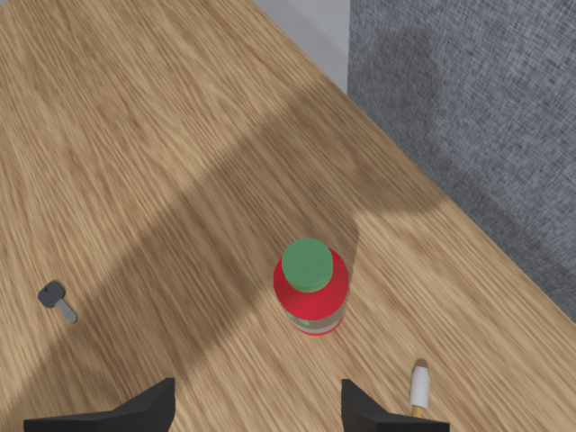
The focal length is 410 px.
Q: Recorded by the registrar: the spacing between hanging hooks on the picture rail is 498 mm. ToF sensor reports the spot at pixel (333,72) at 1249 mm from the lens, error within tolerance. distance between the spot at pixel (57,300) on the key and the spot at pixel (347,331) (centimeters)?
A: Straight line: 20.4 cm.
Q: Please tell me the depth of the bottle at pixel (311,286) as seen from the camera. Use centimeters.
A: 18.3 cm.
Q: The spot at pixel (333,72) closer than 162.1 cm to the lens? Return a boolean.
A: true
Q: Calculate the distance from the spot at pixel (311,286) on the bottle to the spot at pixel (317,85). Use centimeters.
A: 21.9 cm
